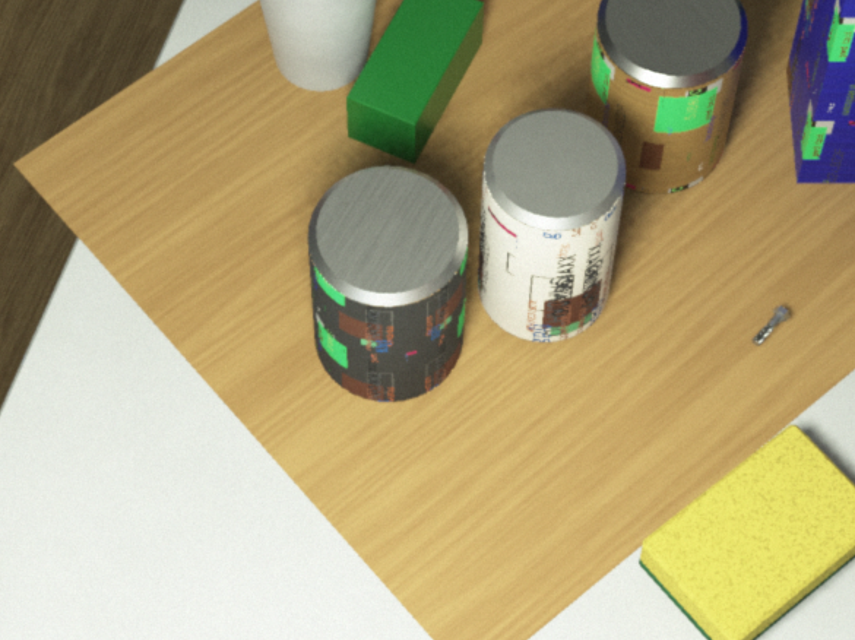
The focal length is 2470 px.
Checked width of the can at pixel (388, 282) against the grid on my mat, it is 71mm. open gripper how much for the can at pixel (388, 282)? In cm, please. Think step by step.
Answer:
Actual size ~ 7.1 cm (as stated)
There's nothing to calculate: the width is 7.1 cm.
